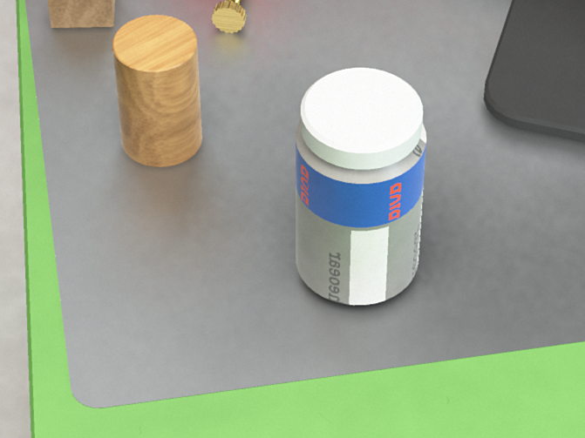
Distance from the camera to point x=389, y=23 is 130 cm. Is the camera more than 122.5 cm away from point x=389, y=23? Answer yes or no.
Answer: Yes
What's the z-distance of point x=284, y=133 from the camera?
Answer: 122.9 cm
